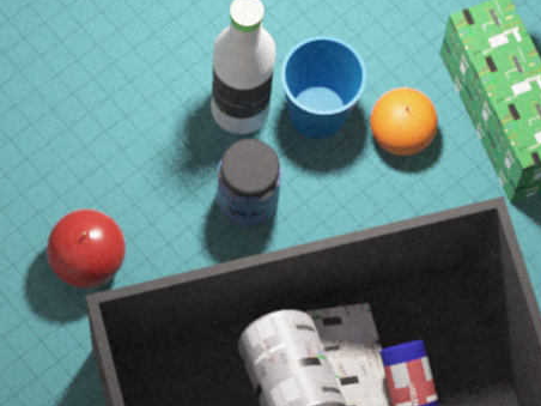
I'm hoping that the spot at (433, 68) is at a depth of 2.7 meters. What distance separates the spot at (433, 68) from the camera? The spot at (433, 68) sits about 2.41 meters away.
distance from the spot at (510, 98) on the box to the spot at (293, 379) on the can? approx 0.38 meters
